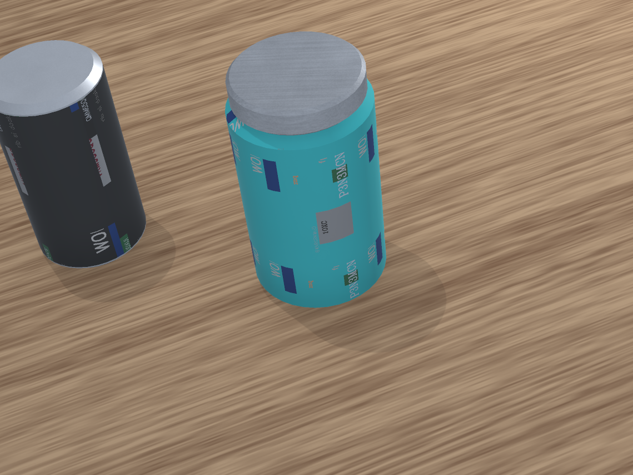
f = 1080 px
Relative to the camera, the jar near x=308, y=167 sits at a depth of 52.5cm.
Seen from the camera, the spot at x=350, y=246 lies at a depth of 57.1cm.
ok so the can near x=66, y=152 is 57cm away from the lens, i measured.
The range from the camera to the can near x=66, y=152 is 57cm.
